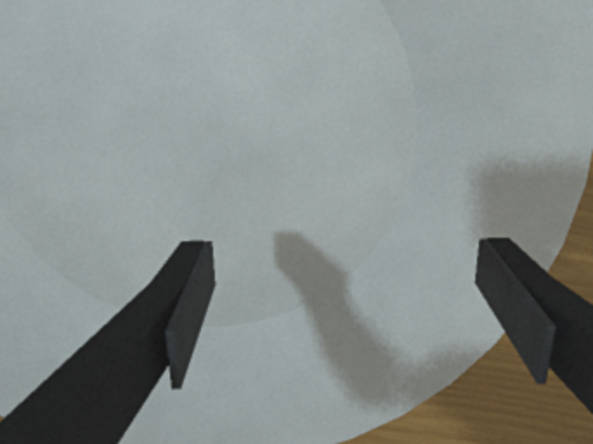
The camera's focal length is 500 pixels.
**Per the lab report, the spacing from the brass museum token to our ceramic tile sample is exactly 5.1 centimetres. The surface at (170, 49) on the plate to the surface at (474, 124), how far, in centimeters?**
10.5 centimetres

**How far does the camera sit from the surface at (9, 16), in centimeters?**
15.8 centimetres

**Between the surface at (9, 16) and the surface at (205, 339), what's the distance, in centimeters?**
13.4 centimetres

